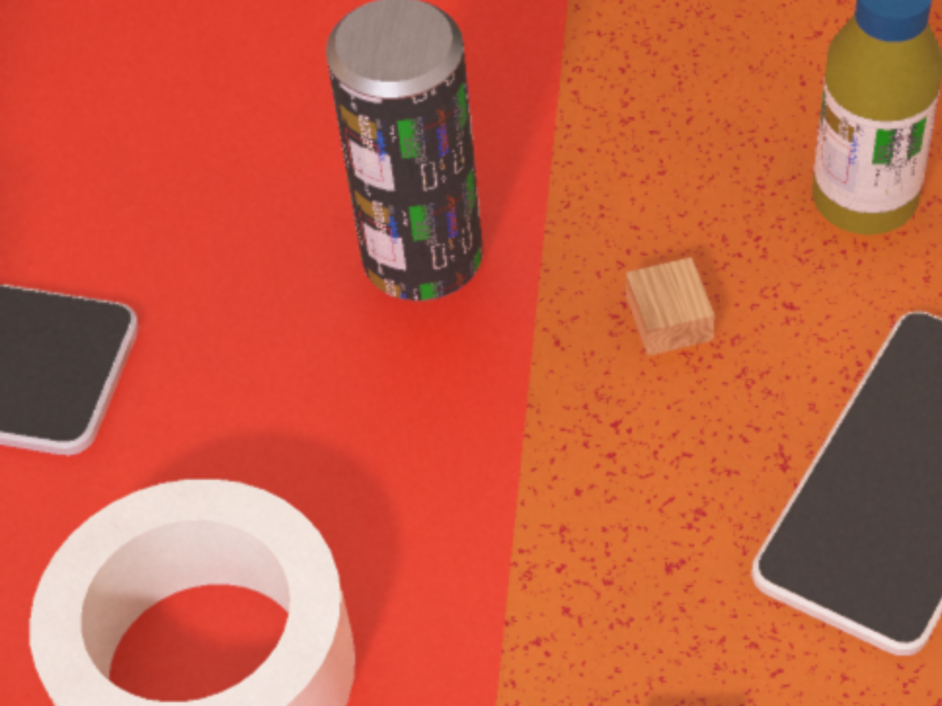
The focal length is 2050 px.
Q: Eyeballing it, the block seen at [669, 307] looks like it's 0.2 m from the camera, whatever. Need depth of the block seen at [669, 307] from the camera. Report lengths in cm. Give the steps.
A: Physical span ≈ 3.2 cm
Opposite edges: (632, 315), (706, 297)
Span in pixels = sqrt((706 - 632)^2 + (315 - 297)^2) = 76 px
Distance from the camera = focal length * physical span / span in pixels = 2050 * 3.2 / 76 = 86.3 cm
